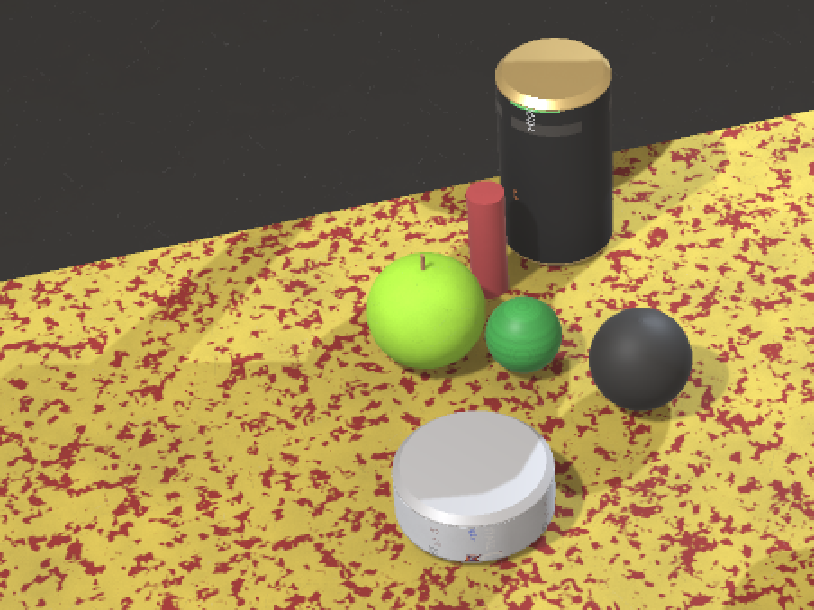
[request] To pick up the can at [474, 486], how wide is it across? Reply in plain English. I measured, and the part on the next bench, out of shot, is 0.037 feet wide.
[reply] It measures about 0.3 feet.
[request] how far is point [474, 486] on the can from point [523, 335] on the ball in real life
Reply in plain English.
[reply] It's about 0.4 feet.
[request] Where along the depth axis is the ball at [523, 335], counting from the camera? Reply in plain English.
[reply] Close to 4.7 feet.
